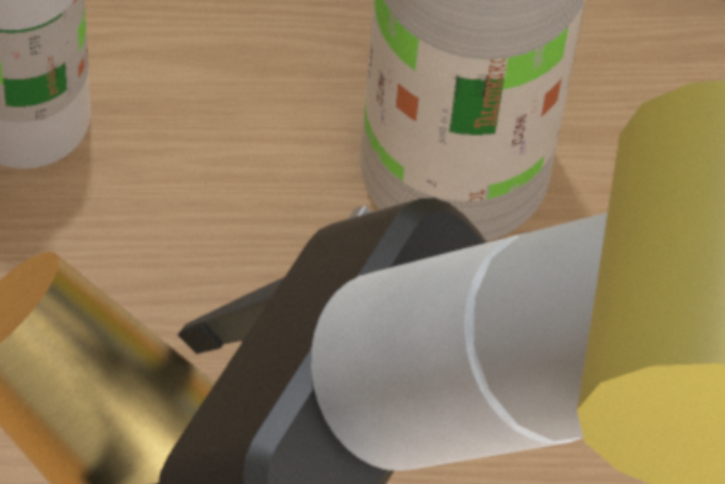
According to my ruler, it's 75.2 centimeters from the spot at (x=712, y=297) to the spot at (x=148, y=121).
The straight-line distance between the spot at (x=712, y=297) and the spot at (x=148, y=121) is 75.2 centimeters.
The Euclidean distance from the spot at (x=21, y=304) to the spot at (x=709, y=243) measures 28.3 centimeters.
